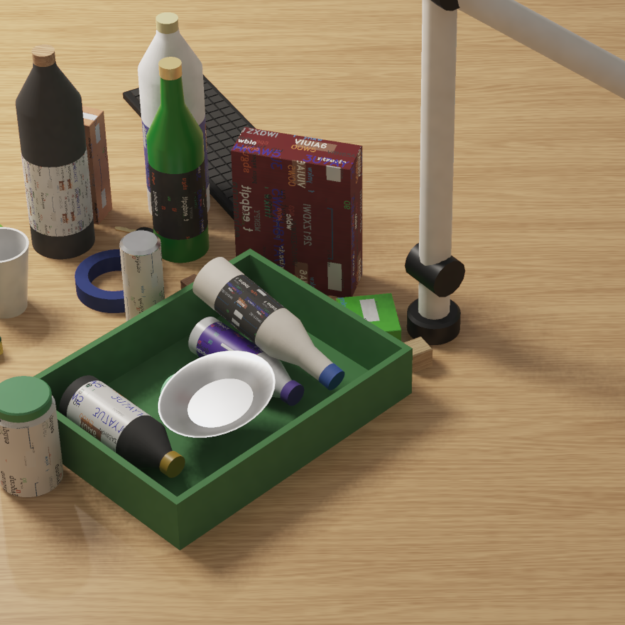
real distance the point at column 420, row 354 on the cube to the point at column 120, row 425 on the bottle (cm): 41
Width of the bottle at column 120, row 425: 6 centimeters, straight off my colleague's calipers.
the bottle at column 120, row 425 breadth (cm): 6
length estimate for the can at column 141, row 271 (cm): 11
